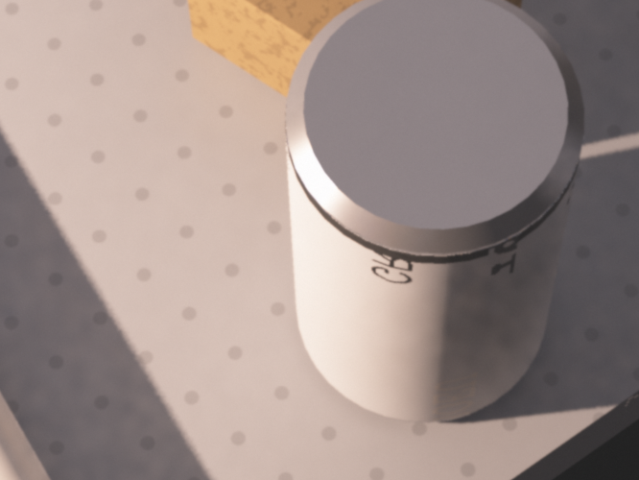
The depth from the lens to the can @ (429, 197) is 0.519 m.
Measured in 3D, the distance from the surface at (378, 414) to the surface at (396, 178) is 0.119 m.
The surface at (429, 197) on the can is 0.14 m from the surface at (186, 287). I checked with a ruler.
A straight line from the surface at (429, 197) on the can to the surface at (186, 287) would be 0.14 m long.
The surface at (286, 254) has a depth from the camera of 0.65 m.
